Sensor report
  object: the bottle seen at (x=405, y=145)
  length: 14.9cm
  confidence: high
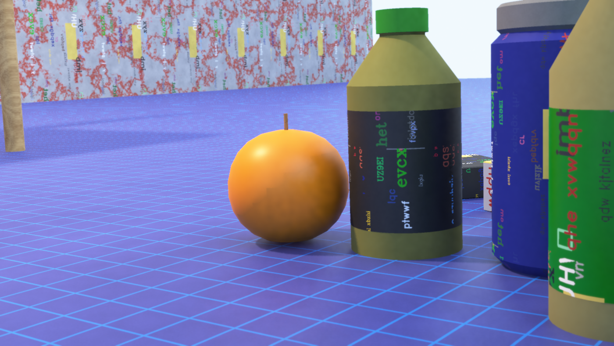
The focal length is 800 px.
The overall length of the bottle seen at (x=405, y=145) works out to 14.9cm.
